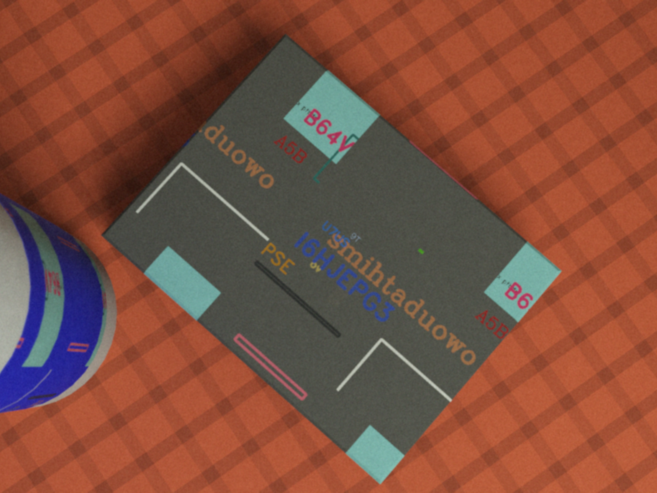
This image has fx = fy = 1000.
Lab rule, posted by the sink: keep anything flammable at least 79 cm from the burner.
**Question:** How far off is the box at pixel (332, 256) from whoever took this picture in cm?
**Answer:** roughly 25.2 cm

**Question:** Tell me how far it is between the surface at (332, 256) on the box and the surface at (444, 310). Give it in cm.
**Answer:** roughly 3.1 cm

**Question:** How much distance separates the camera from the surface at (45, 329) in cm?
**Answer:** roughly 20.1 cm

